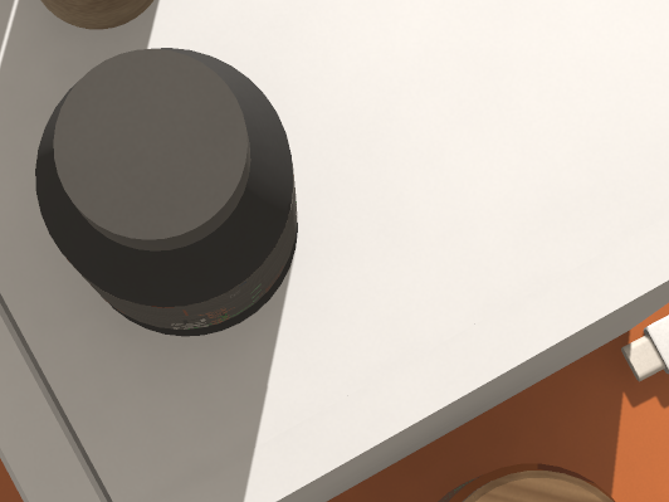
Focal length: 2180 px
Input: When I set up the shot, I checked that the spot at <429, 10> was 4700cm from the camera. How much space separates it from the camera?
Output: It looks closer to 43.1cm, so I'd double-check that 4700cm.
